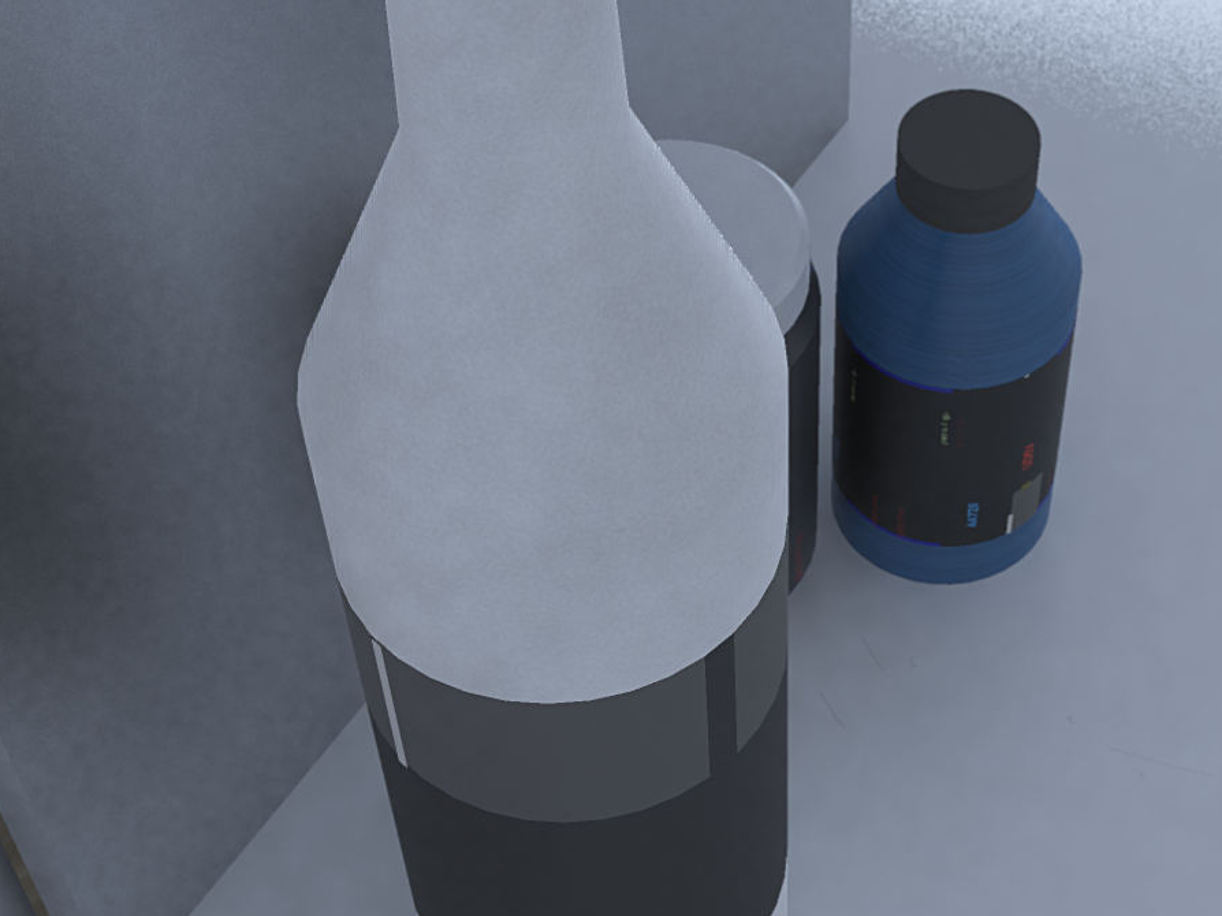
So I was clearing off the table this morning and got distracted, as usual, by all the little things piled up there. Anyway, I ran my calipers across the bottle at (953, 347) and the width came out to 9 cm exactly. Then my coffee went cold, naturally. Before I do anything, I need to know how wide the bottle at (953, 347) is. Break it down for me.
Real span = 9.0 cm, as given
So the width is 9.0 cm.
